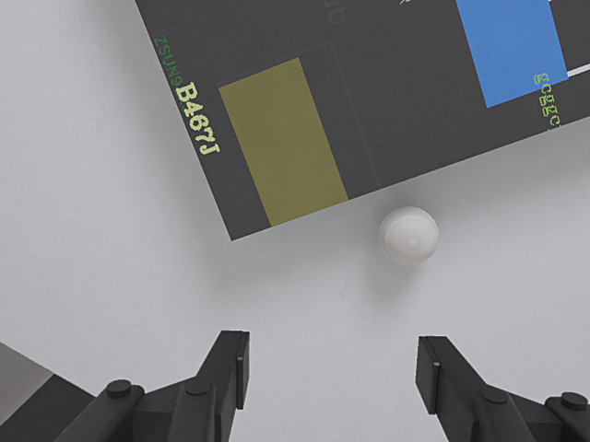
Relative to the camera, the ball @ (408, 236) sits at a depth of 21.5 centimeters.
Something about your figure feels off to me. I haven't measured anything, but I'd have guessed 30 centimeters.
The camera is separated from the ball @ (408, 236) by 21.5 centimeters.
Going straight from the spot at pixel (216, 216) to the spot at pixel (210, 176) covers 3.8 centimeters.
